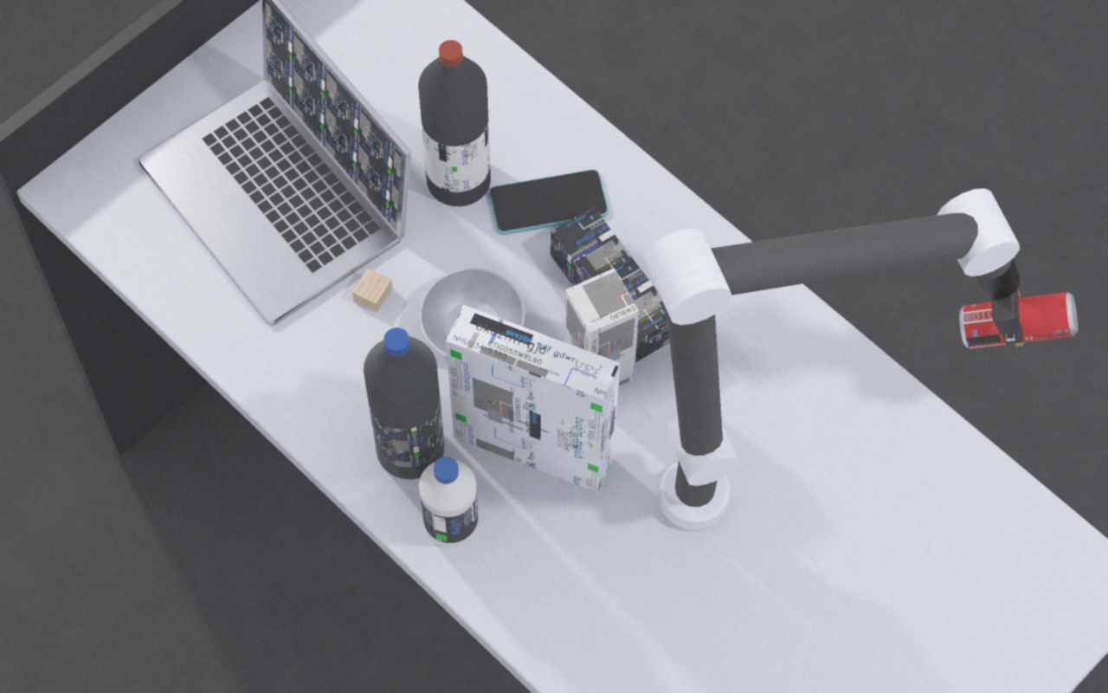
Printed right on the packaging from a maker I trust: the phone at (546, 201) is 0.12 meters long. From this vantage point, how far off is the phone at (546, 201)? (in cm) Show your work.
Real span = 12.0 cm (given)
Edge pixels: (492, 211), (603, 192)
Span in pixels = sqrt((603 - 492)^2 + (211 - 192)^2) = 113 px
Focal length ≈ 2230 px
Depth = focal length * real span / span in pixels = 2230 * 12.0 / 113 = 236.8 cm
